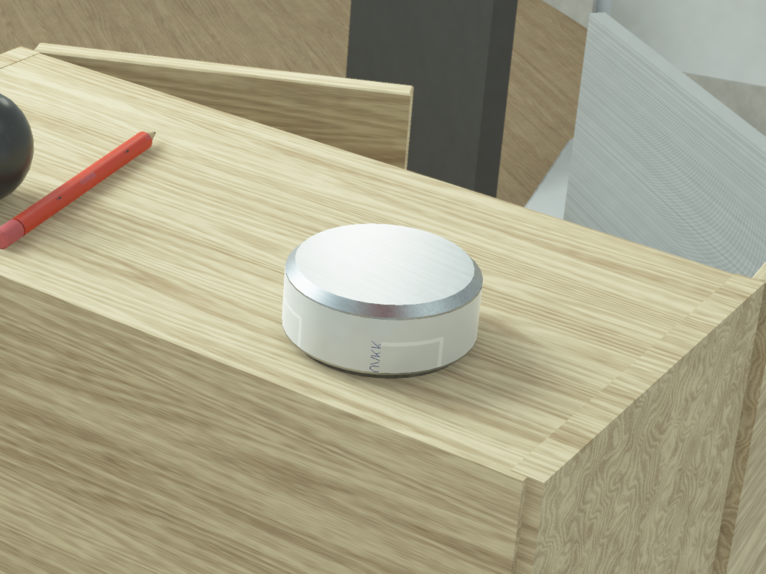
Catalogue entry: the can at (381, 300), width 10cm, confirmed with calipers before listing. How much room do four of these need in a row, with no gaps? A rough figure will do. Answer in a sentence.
Going by the figure you gave, it's 40cm.

